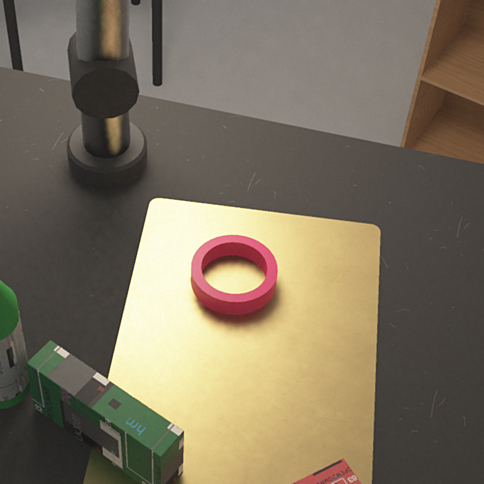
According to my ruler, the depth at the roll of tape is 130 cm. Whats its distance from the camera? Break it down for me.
Distance from the camera ≈ 130.0 cm, as given
Answer: 130.0 cm
